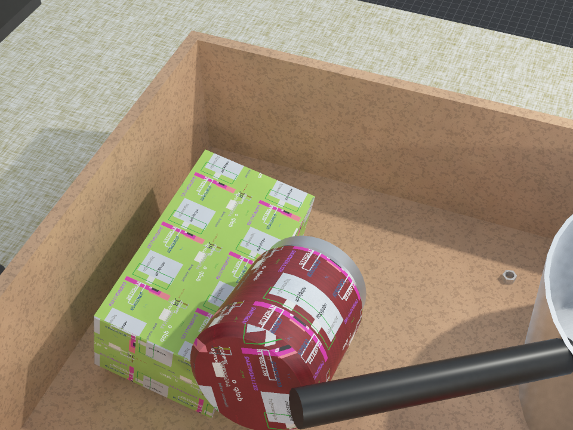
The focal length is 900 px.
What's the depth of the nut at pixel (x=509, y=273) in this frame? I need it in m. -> about 0.702 m
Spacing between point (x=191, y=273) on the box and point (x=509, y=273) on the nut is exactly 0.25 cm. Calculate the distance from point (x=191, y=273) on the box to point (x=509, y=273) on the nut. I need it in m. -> It looks closer to 0.253 m, so I'd double-check that 0.25 cm.
